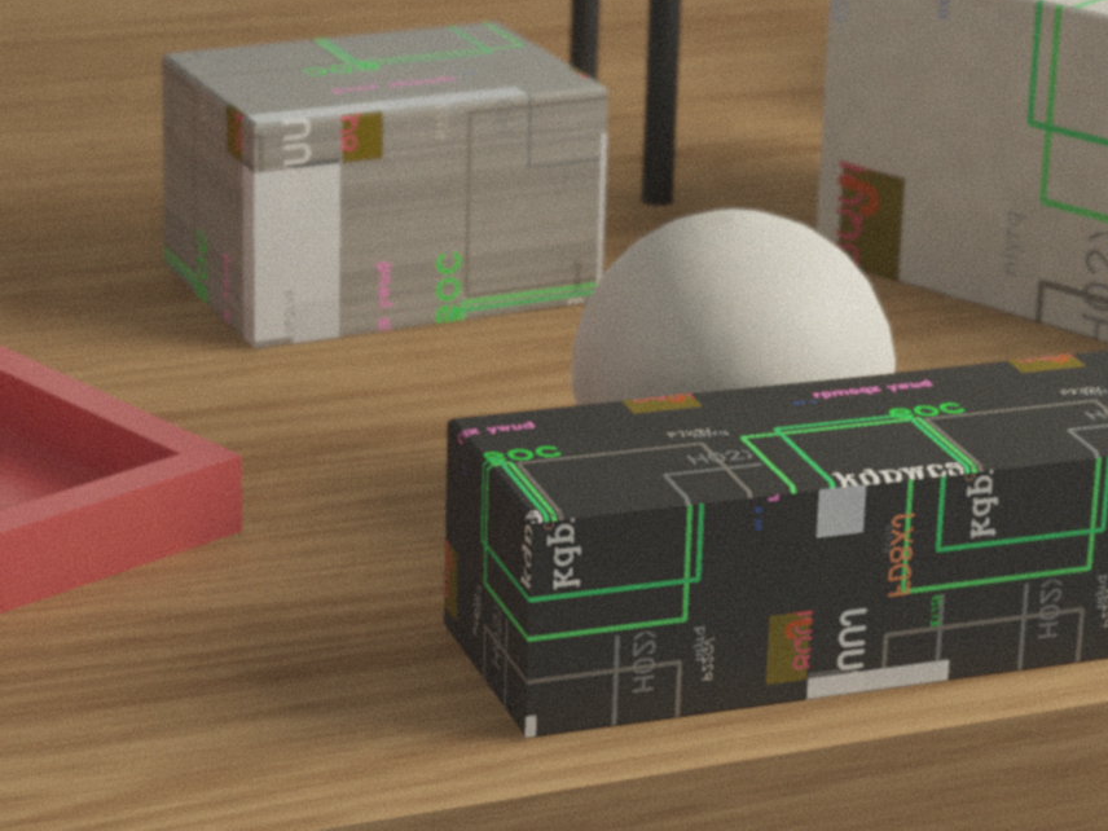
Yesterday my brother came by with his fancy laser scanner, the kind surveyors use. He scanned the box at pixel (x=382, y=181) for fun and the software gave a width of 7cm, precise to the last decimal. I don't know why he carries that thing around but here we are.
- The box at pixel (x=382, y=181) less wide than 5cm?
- Nope.
